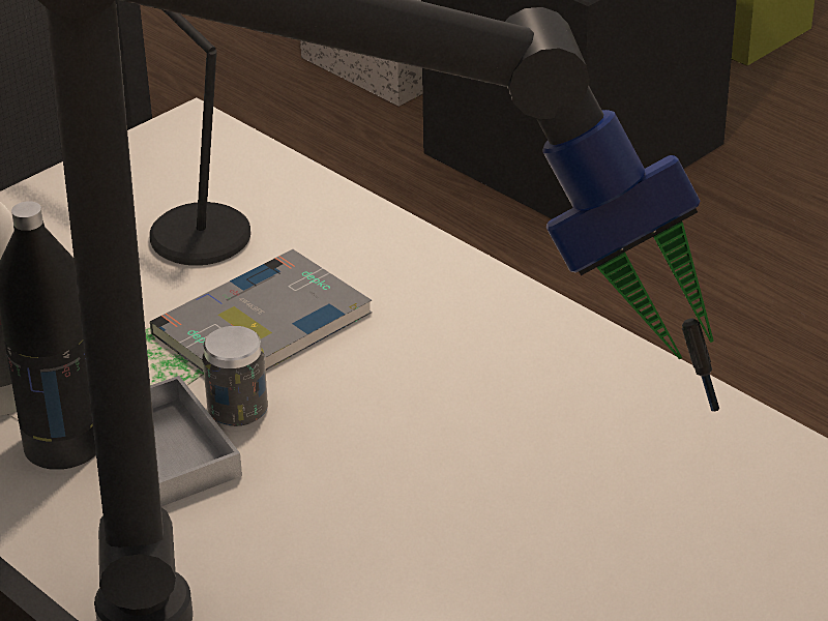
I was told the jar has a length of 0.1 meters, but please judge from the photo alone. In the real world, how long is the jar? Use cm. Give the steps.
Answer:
Depth ≈ 220.9 cm
Edge pixels: (230, 326), (240, 425)
Size in pixels = sqrt((240 - 230)^2 + (425 - 326)^2) = 100 px
Focal length ≈ 1980 px
Real size = depth * size in pixels / focal length = 220.9 * 100 / 1980 = 11.2 cm
